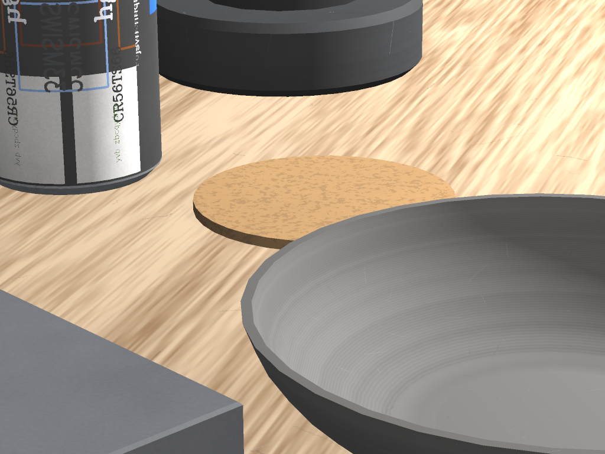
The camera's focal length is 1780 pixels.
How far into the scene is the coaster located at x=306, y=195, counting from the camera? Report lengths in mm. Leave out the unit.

682

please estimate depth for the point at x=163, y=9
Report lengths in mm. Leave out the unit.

847

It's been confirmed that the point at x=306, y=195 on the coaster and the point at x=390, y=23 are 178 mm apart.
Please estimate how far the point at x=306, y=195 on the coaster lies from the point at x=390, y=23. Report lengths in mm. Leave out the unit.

178

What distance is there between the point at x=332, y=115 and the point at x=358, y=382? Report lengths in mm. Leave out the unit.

303

